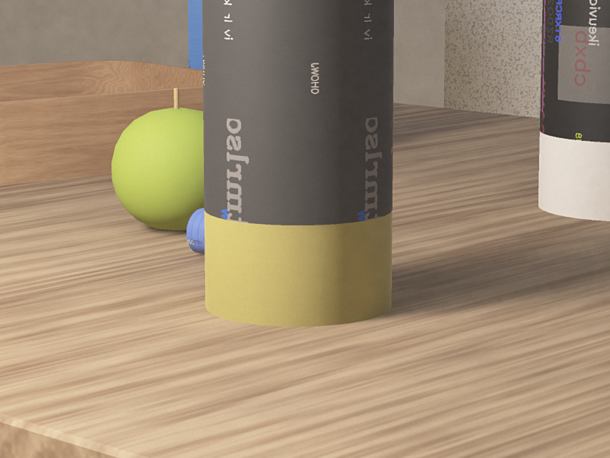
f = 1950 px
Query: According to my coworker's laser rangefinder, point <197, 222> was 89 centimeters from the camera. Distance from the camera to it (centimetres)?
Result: 89
